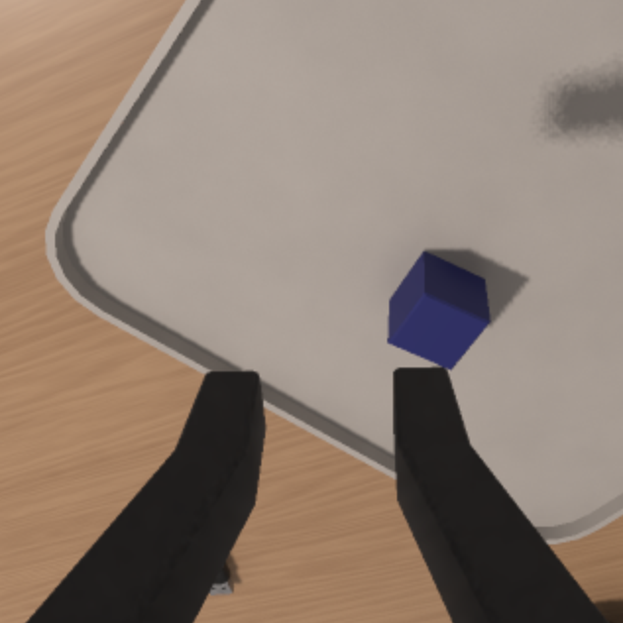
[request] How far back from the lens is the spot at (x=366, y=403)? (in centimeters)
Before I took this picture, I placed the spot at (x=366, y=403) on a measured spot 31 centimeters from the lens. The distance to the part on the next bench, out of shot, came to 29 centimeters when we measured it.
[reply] 31 centimeters
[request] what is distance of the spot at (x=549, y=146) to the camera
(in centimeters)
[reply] 22.9 centimeters
